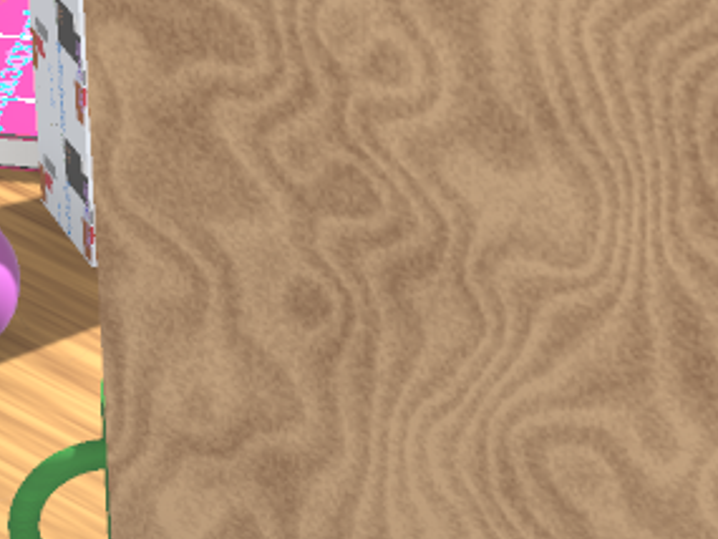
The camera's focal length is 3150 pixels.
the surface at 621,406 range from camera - 30 in
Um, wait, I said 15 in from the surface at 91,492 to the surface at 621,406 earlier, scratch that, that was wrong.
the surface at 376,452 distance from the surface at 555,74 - 5 in
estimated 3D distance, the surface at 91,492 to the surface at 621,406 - 14 in
